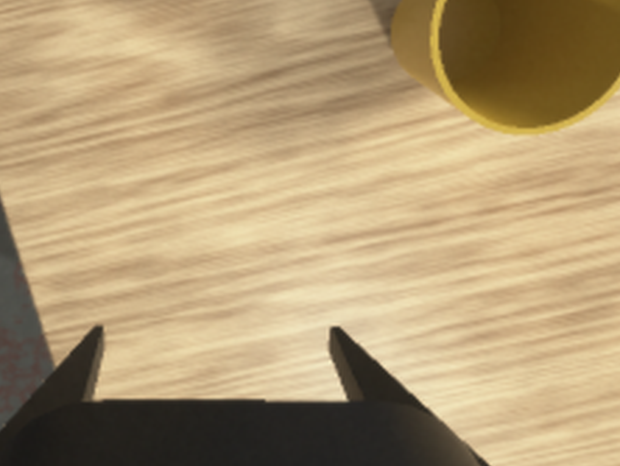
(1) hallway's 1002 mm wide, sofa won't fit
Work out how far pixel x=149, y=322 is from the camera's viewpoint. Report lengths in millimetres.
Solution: 315 mm
